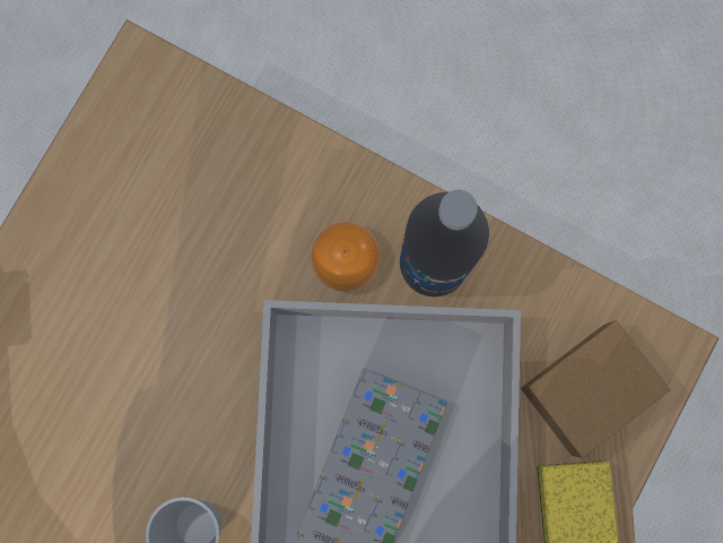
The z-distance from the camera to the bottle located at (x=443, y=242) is 89cm.
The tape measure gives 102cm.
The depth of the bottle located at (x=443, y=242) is 102cm.
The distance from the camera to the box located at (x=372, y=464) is 121cm.
